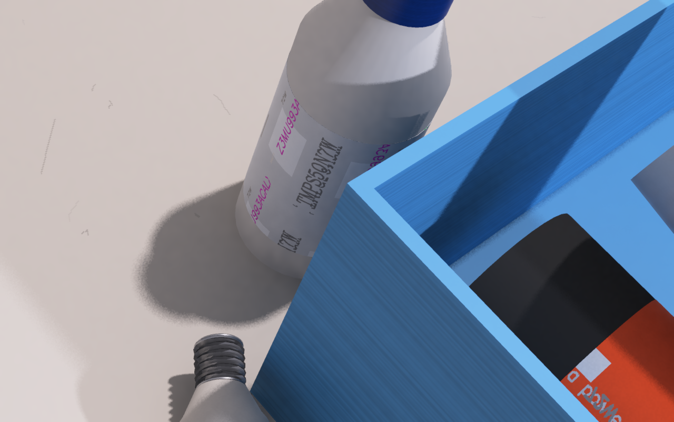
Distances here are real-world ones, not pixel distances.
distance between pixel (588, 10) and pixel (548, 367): 10 in.
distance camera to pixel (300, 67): 15 in.
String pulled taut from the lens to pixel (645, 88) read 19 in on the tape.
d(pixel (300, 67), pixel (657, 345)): 6 in.
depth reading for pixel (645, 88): 19 in.
